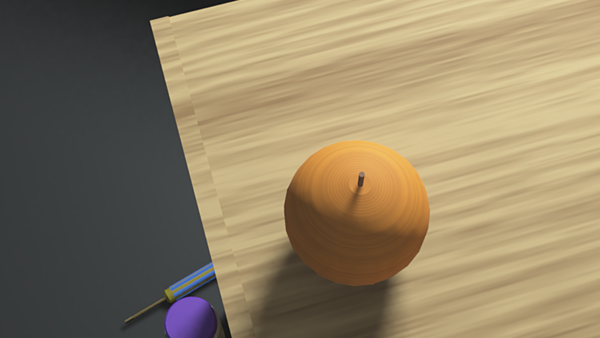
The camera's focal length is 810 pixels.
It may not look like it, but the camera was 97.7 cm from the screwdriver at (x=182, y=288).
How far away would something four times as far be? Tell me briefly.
That comes to 390.8 cm.

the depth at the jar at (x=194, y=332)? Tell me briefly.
That's 87.6 cm.

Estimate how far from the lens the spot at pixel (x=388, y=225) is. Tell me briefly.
The camera is 35.2 cm from the spot at pixel (x=388, y=225).

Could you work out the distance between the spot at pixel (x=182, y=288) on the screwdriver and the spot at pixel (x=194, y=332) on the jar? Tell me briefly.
11 cm

